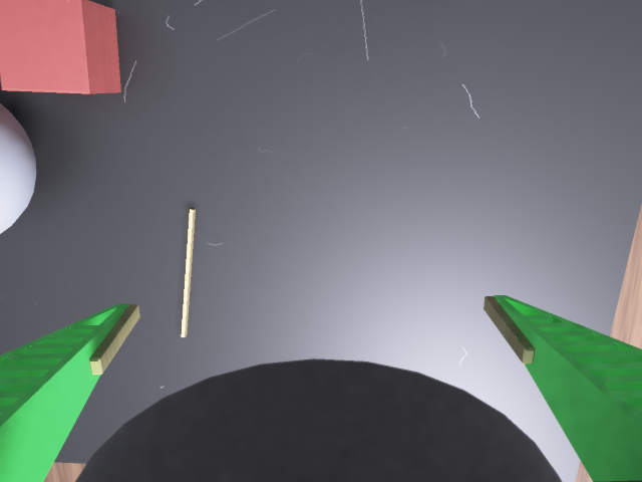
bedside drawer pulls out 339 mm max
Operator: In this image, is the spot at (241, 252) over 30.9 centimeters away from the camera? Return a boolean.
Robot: false
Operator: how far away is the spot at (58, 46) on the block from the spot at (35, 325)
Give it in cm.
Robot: 14.1
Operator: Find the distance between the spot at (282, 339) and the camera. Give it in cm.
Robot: 25.8
